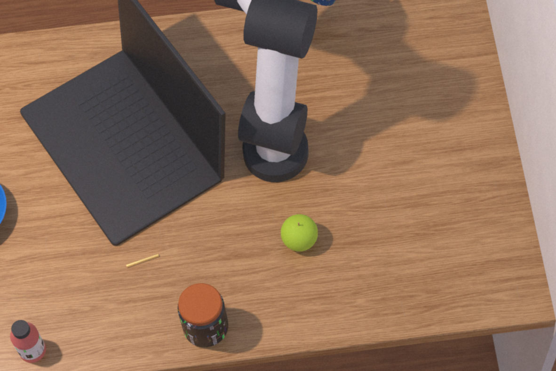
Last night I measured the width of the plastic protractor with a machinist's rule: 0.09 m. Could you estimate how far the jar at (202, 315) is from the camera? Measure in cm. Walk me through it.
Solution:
Actual span ~ 7.9 cm
Endpoints: (180, 320), (225, 309)
Apparent span = sqrt((225 - 180)**2 + (320 - 309)**2) = 46 px
Focal length ~ 1390 px
Distance from the camera = focal length * actual span / apparent span = 1390 * 7.9 / 46 = 238.7 cm
